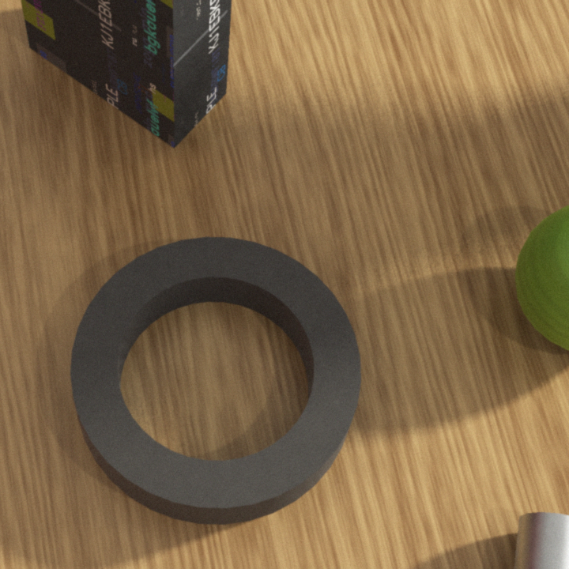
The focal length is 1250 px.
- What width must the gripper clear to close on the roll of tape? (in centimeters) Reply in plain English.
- It measures about 11.1cm.
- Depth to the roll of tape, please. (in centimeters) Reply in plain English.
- 50.2cm.
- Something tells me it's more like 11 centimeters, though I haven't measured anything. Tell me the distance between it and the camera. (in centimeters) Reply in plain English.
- Its depth is about 50.2cm.
